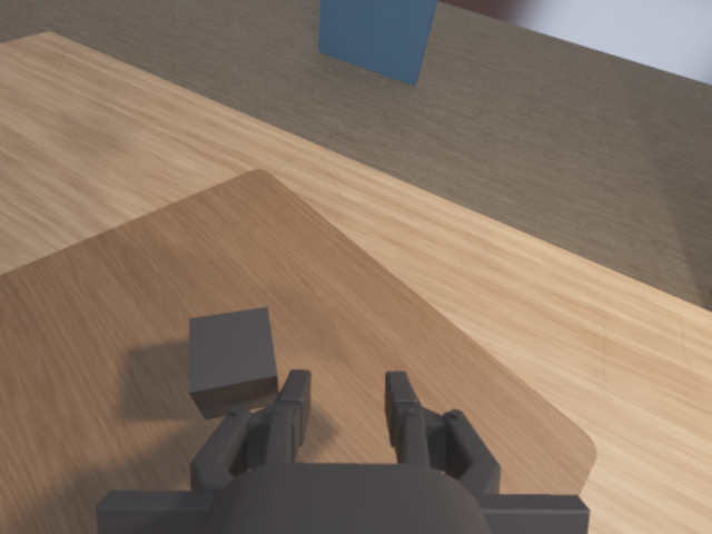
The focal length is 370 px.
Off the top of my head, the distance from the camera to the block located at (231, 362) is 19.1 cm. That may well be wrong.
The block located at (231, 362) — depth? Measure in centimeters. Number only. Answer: 16.6
